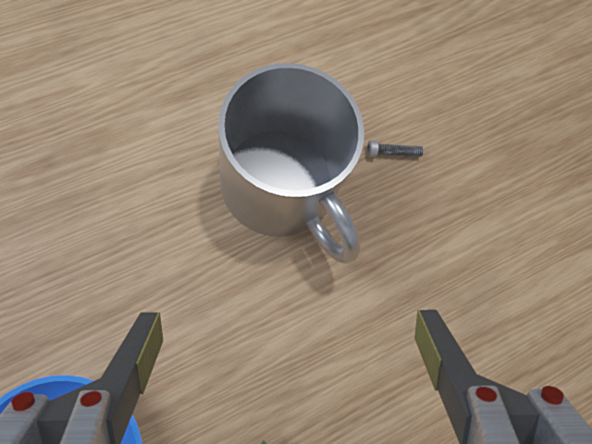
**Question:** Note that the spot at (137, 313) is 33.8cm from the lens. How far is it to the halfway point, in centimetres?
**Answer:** 16.9

